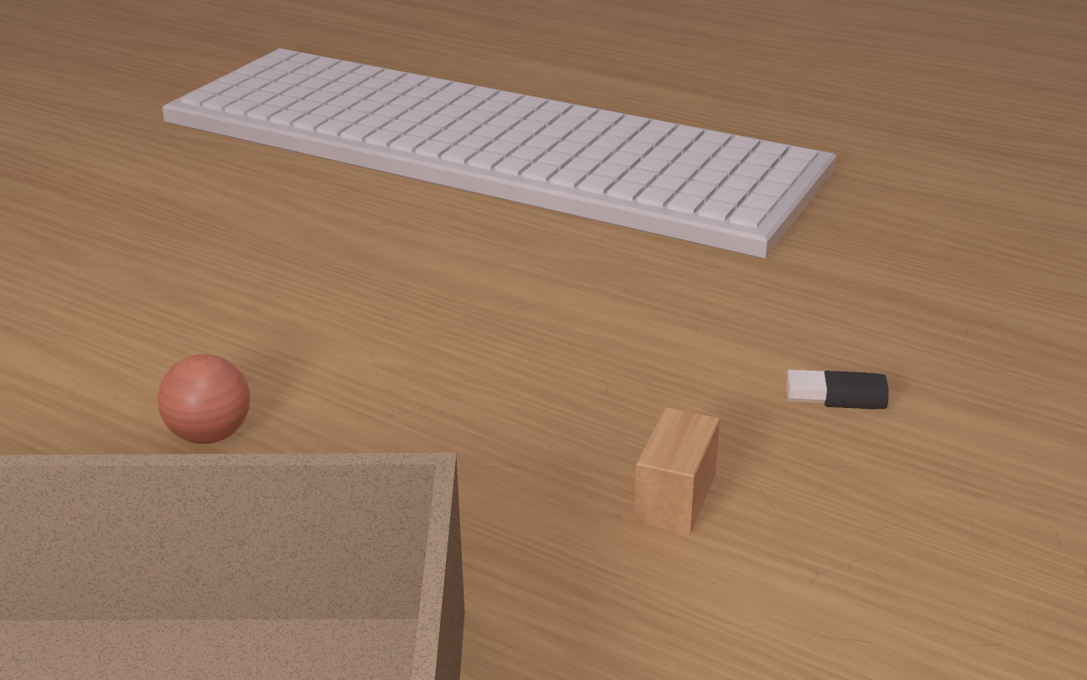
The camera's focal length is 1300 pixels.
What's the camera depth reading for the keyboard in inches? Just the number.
32.2
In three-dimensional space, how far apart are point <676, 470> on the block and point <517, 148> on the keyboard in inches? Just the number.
14.1
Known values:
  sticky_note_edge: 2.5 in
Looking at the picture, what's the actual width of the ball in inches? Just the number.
1.5
